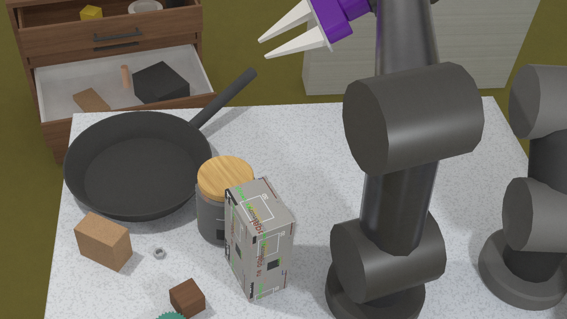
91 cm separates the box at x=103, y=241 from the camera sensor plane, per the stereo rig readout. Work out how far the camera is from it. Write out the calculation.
Distance ~ 91.0 cm (your figure)
Answer: 91.0 cm
